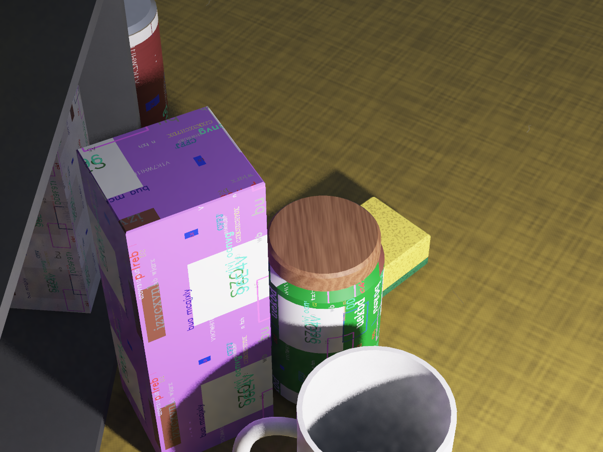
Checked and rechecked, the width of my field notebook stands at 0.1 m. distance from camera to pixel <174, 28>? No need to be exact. Around 1.02 m.
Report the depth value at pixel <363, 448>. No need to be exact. I'd estimate 0.7 m.
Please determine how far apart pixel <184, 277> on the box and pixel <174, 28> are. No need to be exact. ~0.48 m
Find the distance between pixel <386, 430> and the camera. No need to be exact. I'd say 0.68 m.
